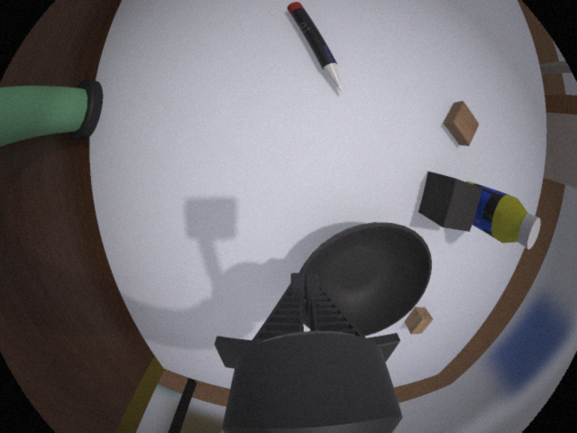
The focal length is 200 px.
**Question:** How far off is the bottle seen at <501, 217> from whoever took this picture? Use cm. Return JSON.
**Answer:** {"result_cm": 10.5}

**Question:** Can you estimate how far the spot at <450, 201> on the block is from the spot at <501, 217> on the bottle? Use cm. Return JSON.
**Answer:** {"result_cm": 6.1}

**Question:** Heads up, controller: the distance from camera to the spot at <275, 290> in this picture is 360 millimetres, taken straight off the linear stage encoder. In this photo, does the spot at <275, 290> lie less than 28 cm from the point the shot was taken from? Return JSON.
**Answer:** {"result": false}

